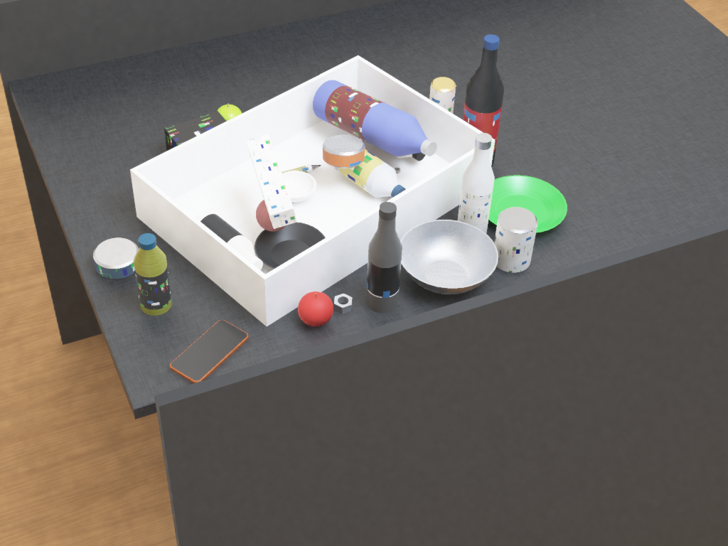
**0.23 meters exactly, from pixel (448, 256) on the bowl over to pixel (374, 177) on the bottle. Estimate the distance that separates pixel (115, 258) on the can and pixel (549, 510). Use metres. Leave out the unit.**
0.96

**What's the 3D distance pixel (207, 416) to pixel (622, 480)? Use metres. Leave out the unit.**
1.01

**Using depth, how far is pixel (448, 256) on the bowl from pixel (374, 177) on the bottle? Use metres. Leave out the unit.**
0.23

